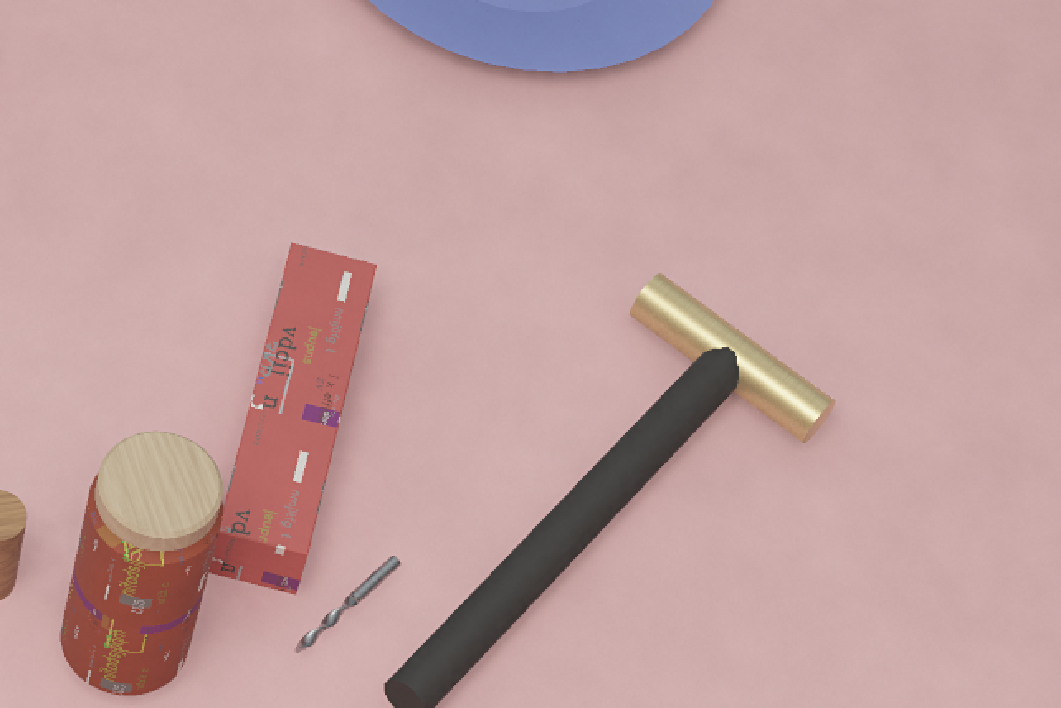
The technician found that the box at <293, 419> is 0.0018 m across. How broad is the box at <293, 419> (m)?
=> It looks closer to 0.04 m, so I'd double-check that 0.0018 m.
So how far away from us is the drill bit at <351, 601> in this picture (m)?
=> roughly 1.89 m
